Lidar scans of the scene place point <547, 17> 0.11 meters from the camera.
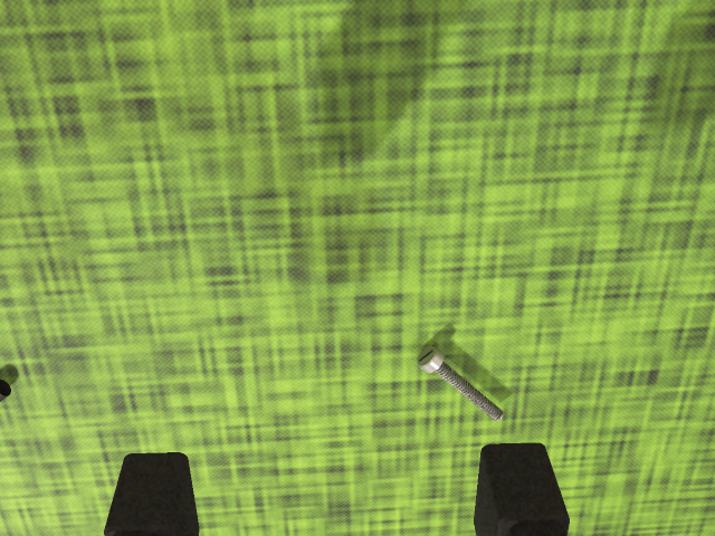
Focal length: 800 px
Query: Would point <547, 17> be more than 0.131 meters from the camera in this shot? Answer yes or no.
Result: No.
